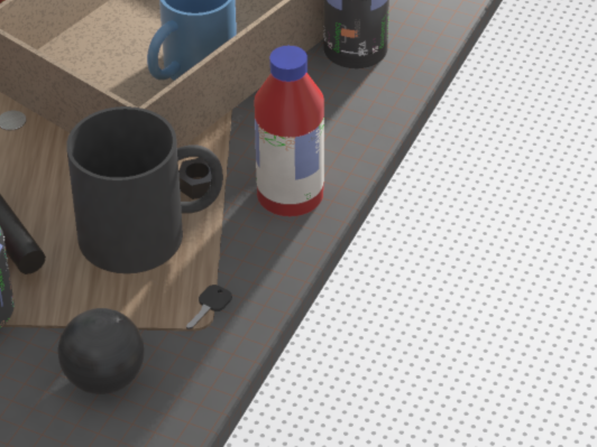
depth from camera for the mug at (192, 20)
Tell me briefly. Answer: Around 1.68 meters.
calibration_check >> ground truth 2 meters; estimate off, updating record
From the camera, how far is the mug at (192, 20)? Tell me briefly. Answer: According to the information above, 2 meters.
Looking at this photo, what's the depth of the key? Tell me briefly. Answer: That's 1.83 meters.
